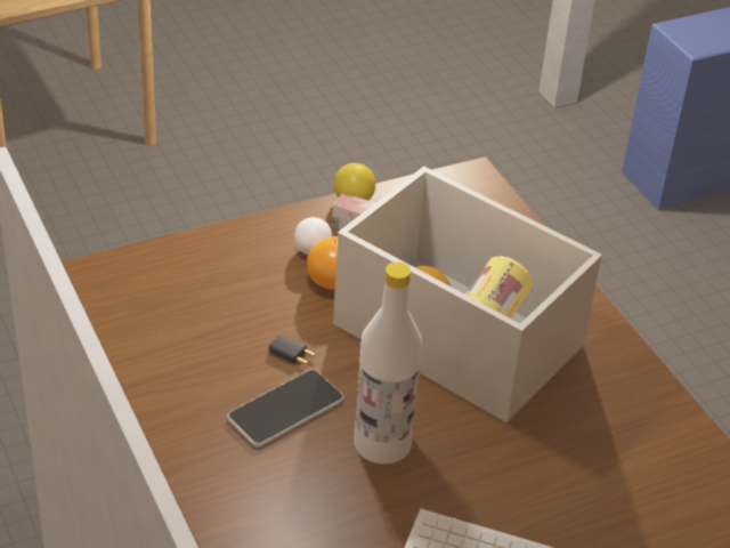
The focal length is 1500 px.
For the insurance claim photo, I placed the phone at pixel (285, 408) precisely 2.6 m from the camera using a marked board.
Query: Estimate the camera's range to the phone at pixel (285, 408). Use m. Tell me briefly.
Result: That's 2.6 m.
